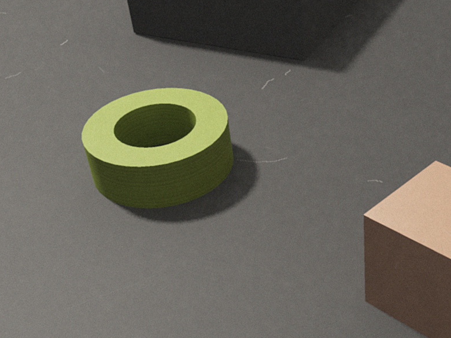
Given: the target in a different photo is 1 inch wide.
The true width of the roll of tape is 2 inches.
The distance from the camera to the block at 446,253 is 9 inches.
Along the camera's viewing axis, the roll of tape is 12 inches out.
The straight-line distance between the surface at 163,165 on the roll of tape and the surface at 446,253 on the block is 5 inches.
